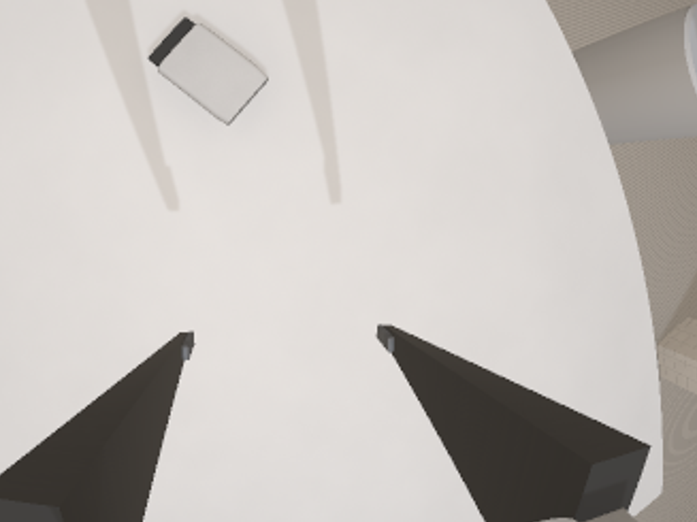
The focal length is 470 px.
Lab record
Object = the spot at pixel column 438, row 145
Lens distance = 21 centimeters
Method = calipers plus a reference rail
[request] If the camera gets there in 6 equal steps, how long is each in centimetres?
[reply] 3.5 centimetres.
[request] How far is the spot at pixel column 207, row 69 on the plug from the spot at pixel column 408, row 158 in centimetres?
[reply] 9.5 centimetres.
